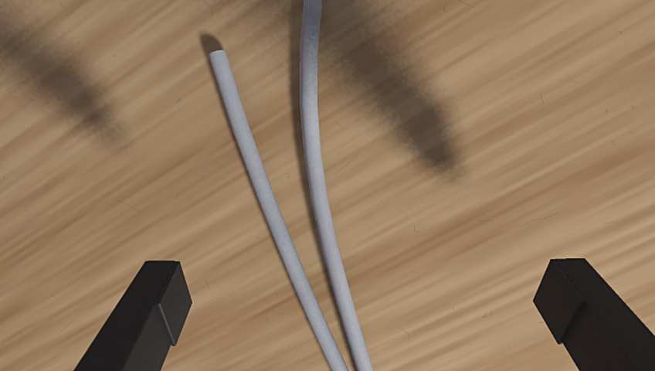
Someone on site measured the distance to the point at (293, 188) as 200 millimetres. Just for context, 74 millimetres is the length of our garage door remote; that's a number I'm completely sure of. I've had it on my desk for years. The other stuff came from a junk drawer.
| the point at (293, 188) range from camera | 200 millimetres |
